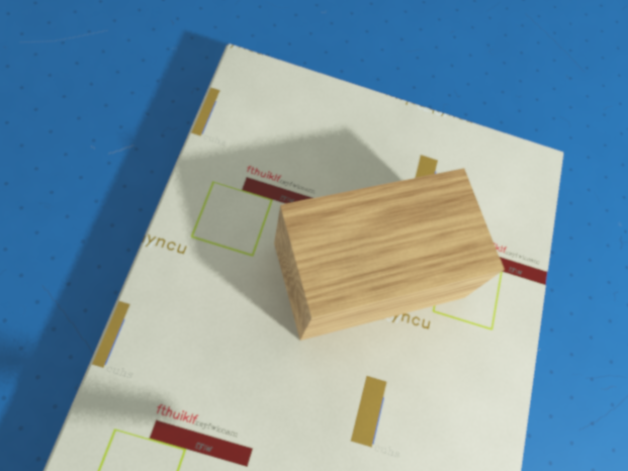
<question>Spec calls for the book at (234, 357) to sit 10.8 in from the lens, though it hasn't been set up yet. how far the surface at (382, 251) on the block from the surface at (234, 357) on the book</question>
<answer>2.5 in.</answer>
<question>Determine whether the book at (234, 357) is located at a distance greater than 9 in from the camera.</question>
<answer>No.</answer>
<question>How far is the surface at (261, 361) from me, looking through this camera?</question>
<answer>7.7 in.</answer>
